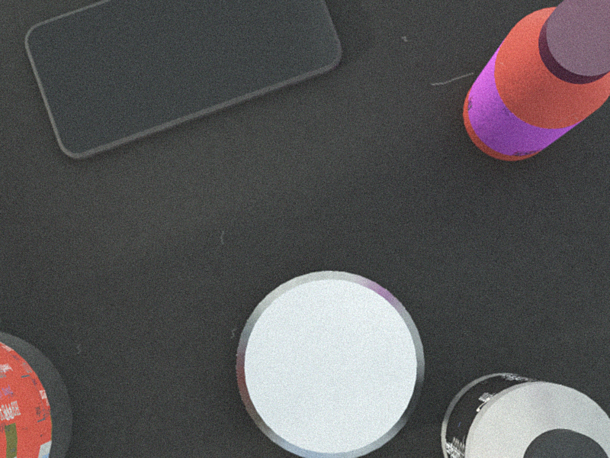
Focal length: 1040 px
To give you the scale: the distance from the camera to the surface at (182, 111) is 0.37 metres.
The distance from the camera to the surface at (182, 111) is 0.37 metres.
